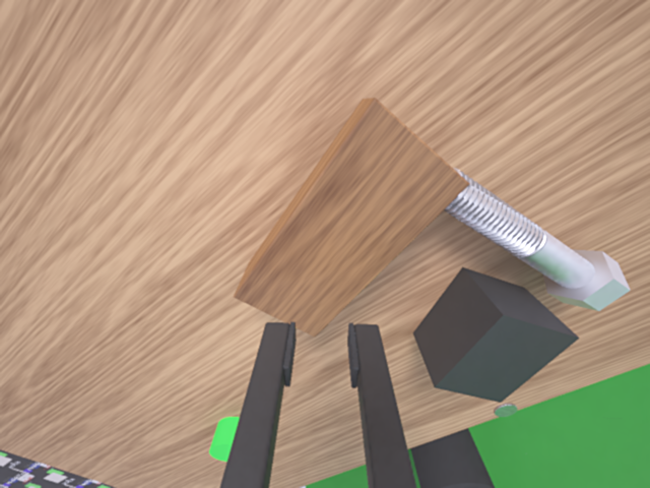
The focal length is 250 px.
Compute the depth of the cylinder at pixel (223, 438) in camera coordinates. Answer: 24 cm
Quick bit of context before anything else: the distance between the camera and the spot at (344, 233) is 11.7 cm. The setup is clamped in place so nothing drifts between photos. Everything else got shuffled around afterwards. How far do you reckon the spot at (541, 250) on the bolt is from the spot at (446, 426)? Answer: 23.3 cm
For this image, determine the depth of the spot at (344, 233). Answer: 11.7 cm
